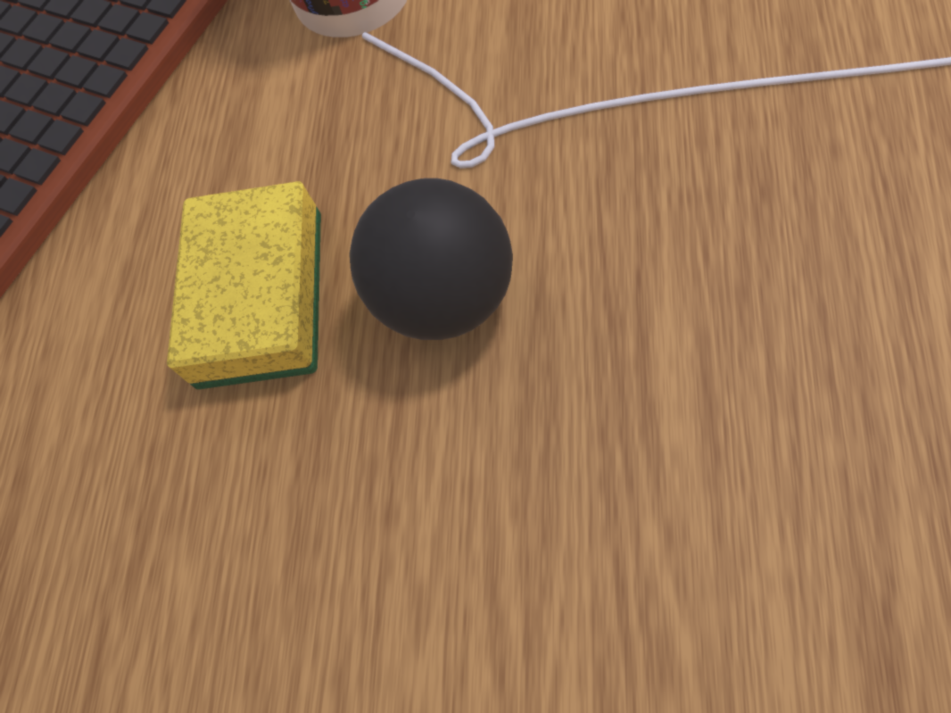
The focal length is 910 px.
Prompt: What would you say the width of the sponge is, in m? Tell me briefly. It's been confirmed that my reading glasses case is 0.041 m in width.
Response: Probably around 0.06 m.

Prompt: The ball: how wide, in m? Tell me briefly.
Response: Probably around 0.064 m.

